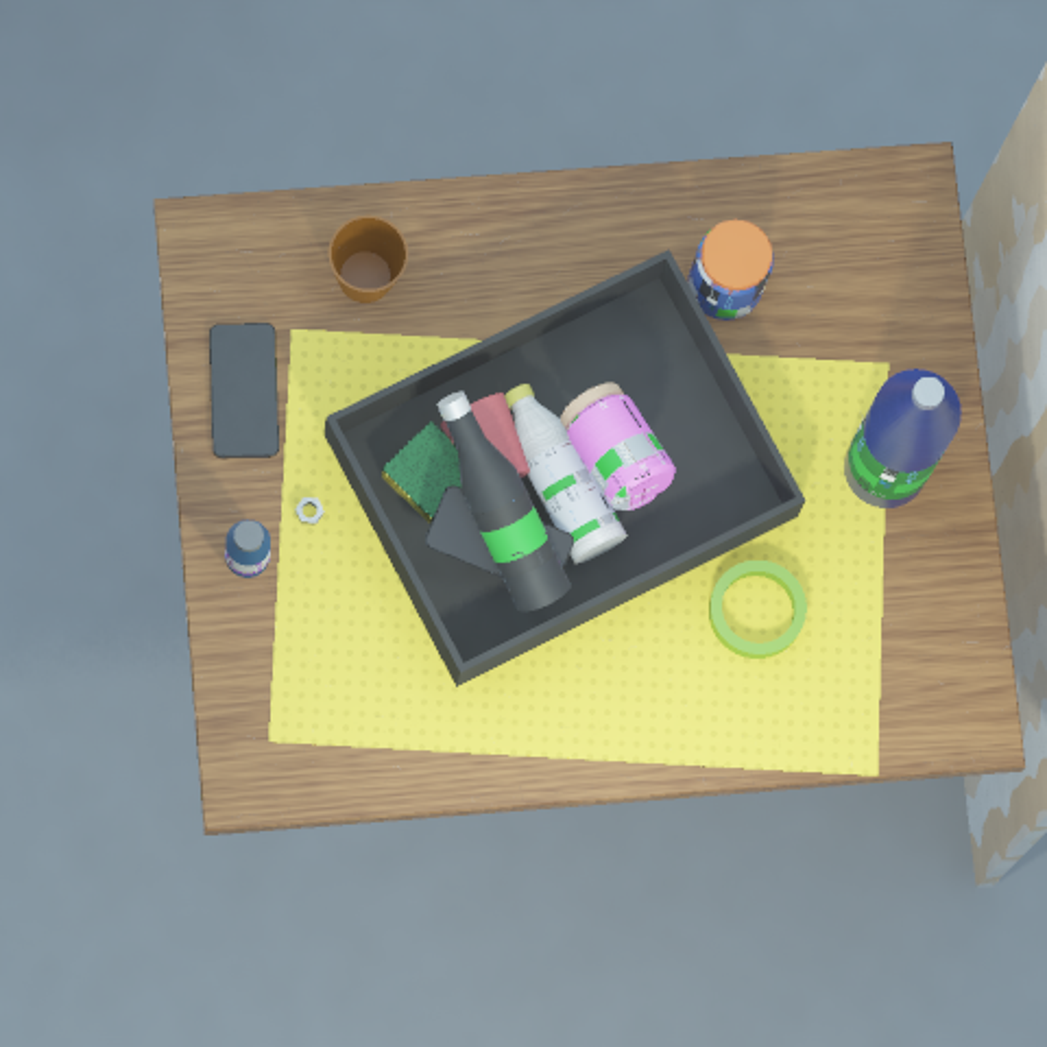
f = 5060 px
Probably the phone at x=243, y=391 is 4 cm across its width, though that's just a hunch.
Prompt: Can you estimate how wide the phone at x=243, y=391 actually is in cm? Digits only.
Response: 7

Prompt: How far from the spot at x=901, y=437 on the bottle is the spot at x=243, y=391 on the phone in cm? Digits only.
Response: 70

